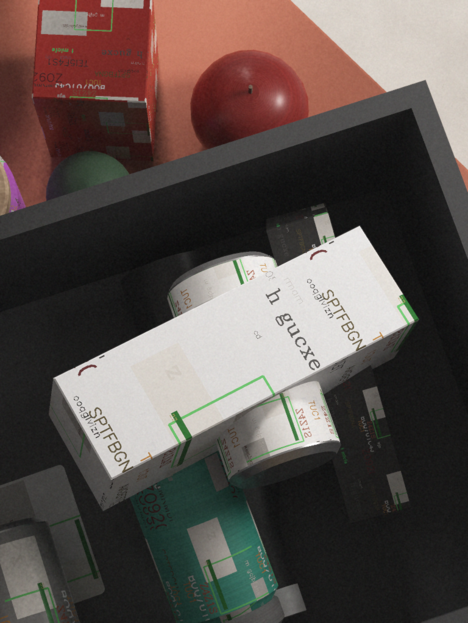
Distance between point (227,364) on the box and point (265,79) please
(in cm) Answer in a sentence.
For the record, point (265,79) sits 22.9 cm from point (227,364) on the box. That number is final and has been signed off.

No need to estimate: it's 22.9 cm.

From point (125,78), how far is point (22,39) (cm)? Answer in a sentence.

It comes to 16.1 cm.

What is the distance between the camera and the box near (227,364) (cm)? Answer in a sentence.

The camera is 97.7 cm from the box near (227,364).

